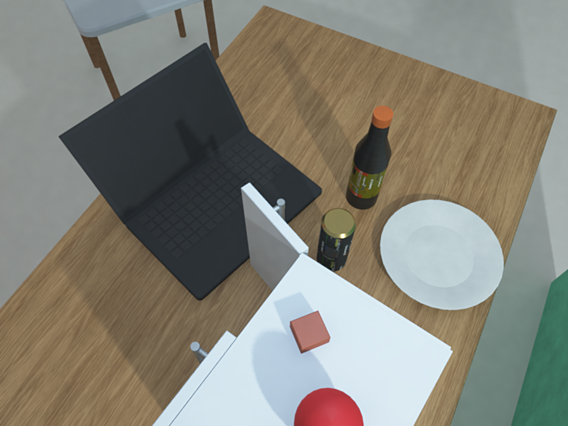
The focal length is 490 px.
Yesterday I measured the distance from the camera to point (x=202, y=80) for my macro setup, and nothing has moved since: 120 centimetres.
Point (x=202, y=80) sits 120 centimetres from the camera.
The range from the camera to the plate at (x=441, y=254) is 114.6 centimetres.
